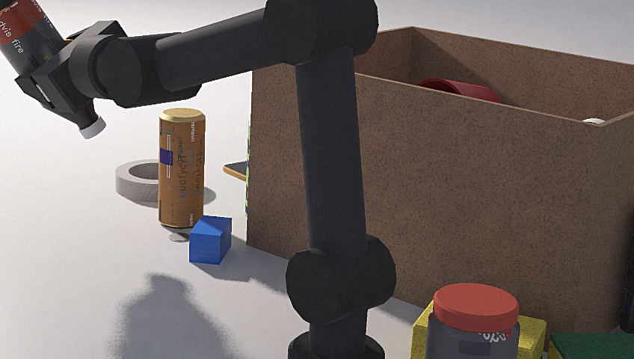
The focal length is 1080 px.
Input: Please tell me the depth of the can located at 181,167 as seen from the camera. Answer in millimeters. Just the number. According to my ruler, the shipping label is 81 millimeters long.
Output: 1235
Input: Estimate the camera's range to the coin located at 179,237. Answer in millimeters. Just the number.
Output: 1230
